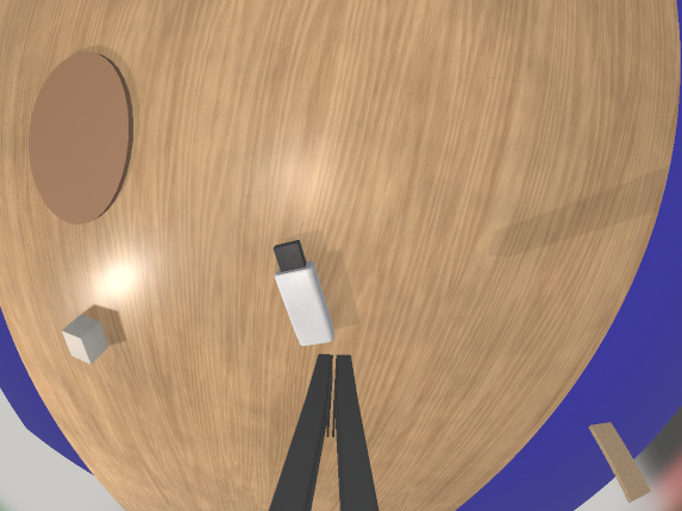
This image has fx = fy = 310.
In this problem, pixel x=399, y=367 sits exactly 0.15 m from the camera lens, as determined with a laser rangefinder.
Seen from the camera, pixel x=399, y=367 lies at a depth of 0.15 m.
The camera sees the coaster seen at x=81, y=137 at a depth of 0.108 m.
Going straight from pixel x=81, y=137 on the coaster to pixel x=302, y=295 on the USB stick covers 0.141 m.
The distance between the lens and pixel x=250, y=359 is 0.153 m.
